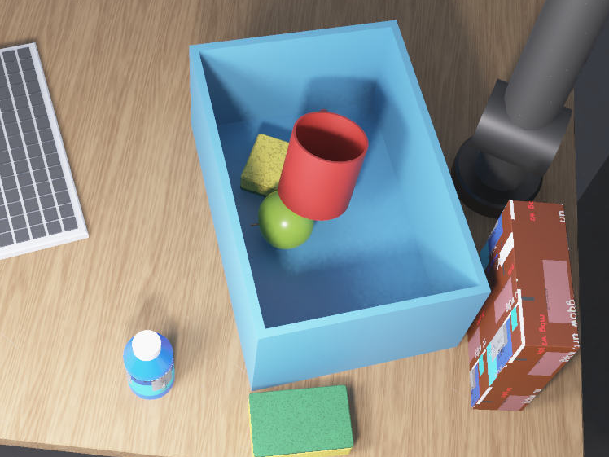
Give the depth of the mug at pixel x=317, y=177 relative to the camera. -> approx. 45.5 in
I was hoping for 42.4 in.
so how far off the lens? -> approx. 45.5 in
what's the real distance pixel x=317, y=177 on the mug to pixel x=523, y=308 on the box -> approx. 11.3 in
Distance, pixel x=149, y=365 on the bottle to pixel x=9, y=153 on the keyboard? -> approx. 14.6 in
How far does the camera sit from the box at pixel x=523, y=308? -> approx. 40.3 in
